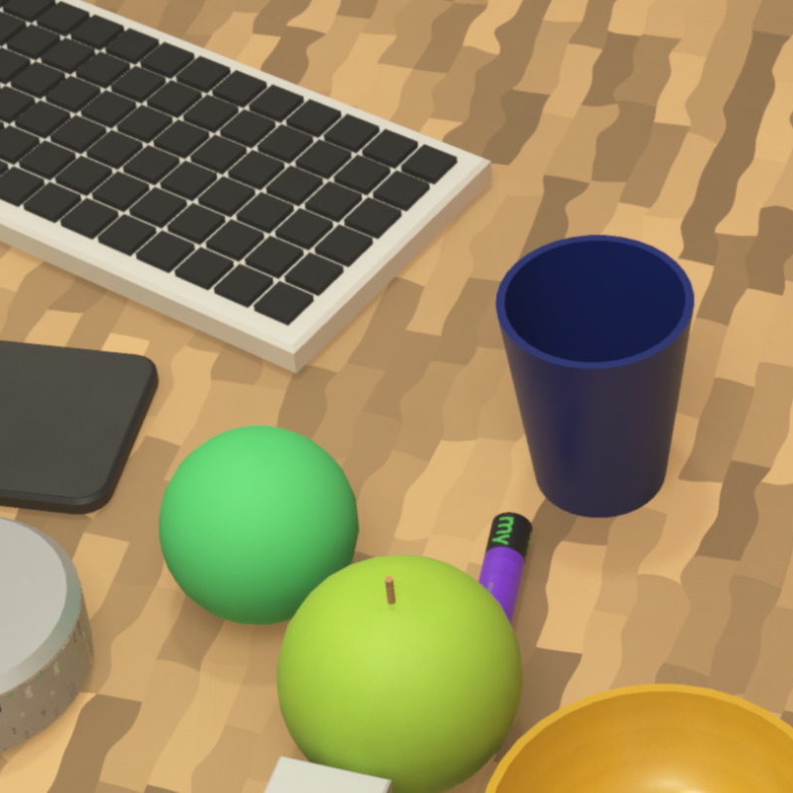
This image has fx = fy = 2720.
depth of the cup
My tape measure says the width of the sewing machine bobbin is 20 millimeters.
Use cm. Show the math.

Physical size ≈ 5.9 cm
Endpoints: (515, 395), (684, 355)
Size in pixels = √((684 - 515)² + (395 - 355)²) = 174 px
Depth = focal length · physical size / size in pixels = 2720 · 5.9 / 174 = 92.2 cm
